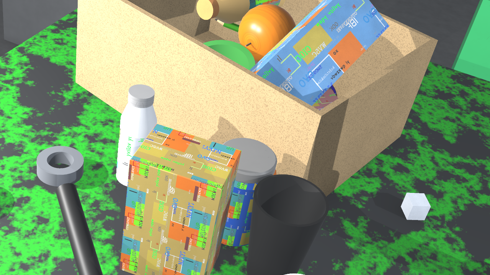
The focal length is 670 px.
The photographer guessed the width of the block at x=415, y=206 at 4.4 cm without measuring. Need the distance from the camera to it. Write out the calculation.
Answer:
Actual size ≈ 3.9 cm
Opposite edges: (400, 205), (430, 207)
Apparent size = √((430 - 400)² + (207 - 205)²) = 30 px
Depth = focal length · actual size / apparent size = 670 · 3.9 / 30 = 87.1 cm
